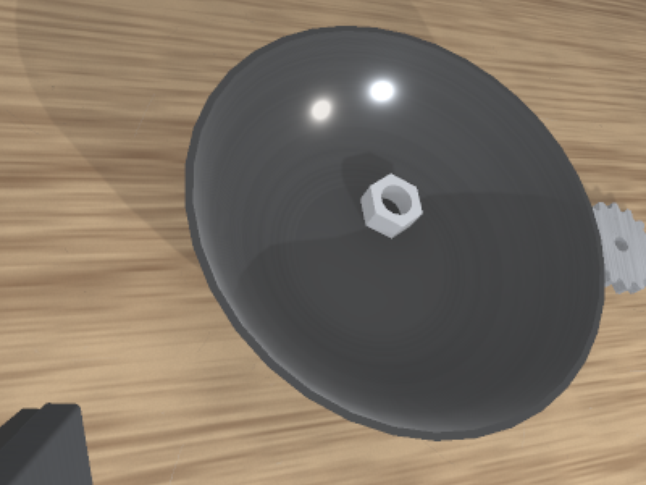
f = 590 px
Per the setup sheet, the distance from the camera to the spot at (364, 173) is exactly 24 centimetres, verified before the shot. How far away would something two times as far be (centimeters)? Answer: 48 cm
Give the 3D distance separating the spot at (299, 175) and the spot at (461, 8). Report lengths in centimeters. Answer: 15.2 cm
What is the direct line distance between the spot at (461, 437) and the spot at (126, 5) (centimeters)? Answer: 20.7 cm
